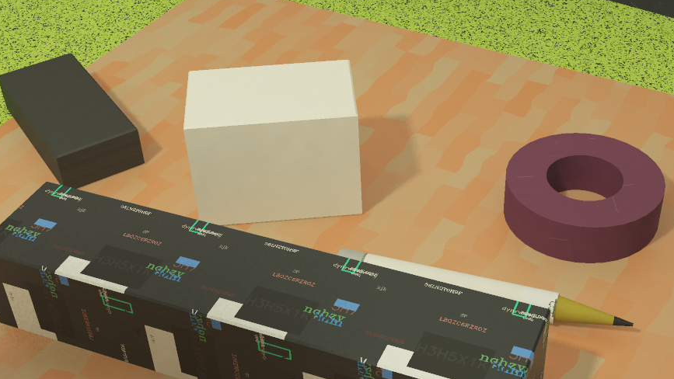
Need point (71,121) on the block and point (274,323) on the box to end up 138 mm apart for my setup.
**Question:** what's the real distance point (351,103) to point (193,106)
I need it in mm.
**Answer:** 65

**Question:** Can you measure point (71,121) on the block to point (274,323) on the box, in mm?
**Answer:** 187

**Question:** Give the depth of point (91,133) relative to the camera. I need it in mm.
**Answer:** 465

